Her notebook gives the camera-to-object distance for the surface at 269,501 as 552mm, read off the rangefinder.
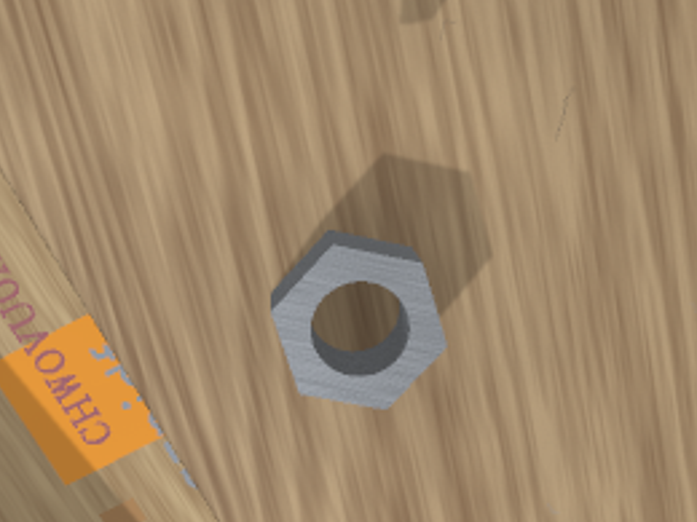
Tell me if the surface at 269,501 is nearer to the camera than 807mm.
Yes.
